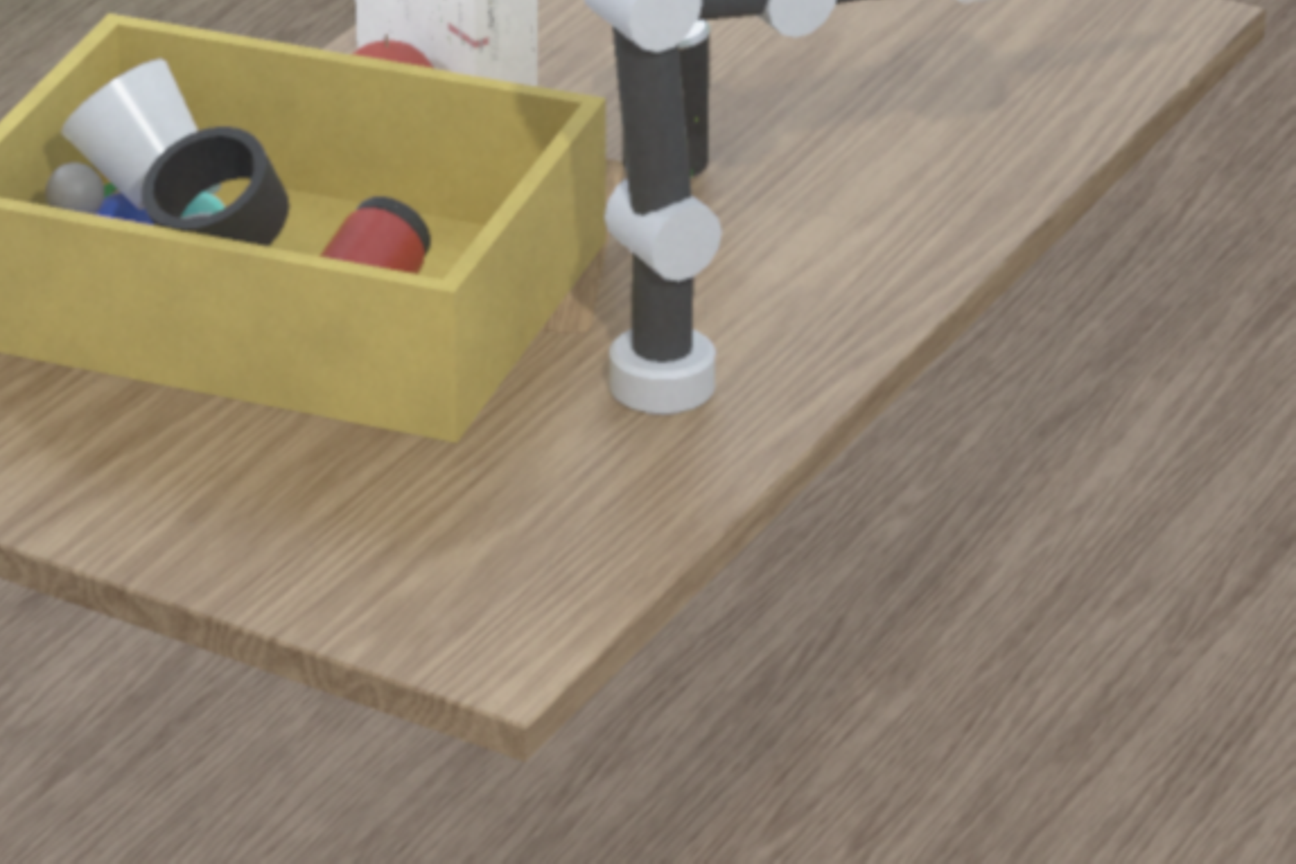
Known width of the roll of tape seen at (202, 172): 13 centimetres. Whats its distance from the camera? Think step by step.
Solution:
Actual size ≈ 13.0 cm (your figure)
Edges: (150, 169), (285, 193)
Size in the image = sqrt((285 - 150)^2 + (193 - 169)^2) = 137 px
Focal length ≈ 4810 px
Depth = focal length * actual size / size in the image = 4810 * 13.0 / 137 = 456.4 cm
